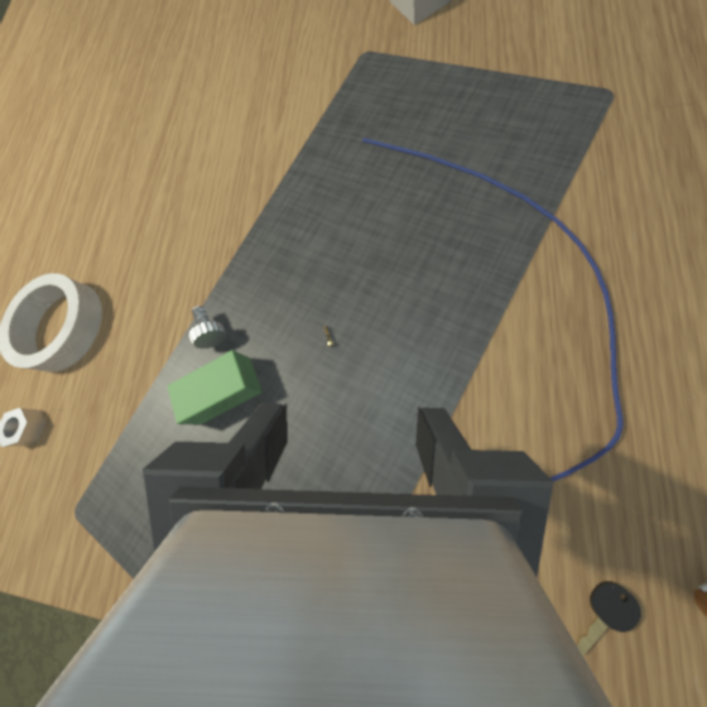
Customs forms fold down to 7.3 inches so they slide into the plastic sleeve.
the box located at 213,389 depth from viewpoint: 9.9 inches
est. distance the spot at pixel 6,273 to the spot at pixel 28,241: 1.8 inches
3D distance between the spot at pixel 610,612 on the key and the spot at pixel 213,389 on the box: 11.5 inches
